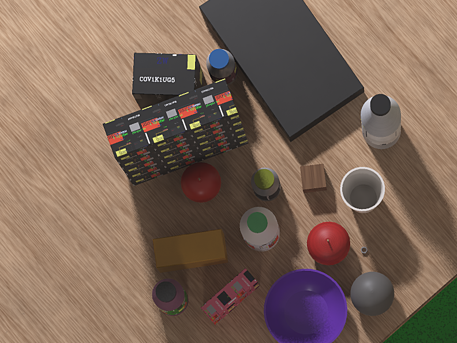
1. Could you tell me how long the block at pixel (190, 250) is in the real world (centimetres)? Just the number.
11
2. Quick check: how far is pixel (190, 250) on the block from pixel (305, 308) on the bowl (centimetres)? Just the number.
20
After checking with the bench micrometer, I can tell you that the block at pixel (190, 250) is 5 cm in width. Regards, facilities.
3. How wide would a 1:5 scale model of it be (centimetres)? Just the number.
1
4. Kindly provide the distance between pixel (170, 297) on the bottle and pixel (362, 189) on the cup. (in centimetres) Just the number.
35
